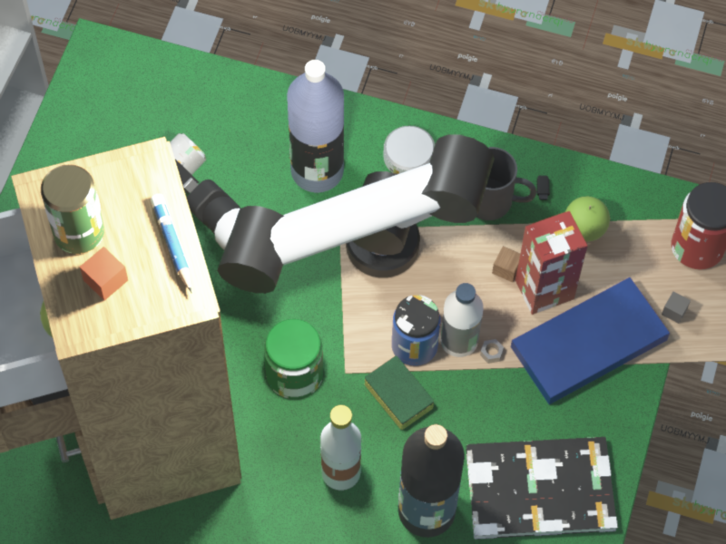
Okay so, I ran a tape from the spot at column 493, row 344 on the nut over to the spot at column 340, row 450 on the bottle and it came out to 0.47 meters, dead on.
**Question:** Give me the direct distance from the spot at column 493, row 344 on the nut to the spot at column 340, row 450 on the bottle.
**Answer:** Using the given value, 0.47 meters.

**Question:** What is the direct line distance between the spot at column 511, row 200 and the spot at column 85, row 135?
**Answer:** It comes to 0.93 meters.

